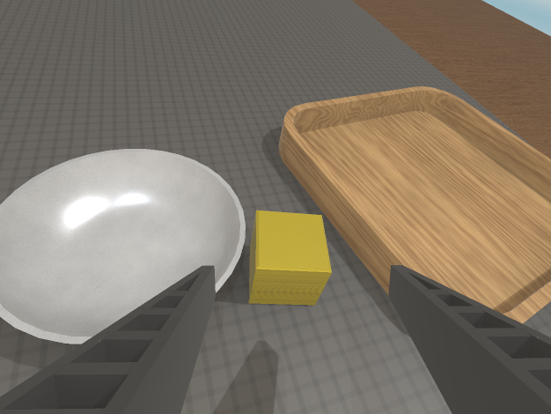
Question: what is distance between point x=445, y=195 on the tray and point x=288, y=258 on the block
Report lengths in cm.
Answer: 18.5 centimetres

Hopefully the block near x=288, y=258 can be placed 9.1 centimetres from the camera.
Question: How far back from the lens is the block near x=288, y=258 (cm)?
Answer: 17.3 centimetres

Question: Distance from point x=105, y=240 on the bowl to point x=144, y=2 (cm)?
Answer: 42.8 centimetres

